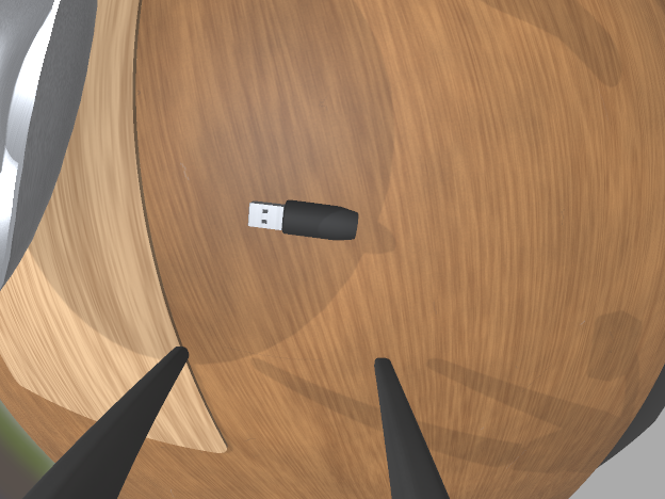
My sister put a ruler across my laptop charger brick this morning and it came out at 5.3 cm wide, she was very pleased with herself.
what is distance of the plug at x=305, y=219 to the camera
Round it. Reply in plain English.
The distance from the camera to the plug at x=305, y=219 is 9 cm.

